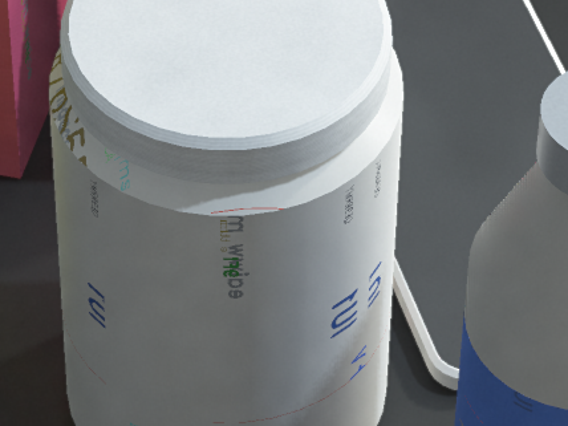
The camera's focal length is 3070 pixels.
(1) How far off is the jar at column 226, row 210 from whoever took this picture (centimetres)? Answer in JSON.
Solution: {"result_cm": 69.9}
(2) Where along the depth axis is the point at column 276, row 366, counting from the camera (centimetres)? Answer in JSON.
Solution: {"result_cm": 74.1}
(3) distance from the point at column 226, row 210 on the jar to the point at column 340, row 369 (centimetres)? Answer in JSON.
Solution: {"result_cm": 7.5}
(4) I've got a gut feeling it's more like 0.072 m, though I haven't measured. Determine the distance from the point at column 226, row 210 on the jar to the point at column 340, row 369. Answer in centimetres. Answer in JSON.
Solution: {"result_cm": 7.5}
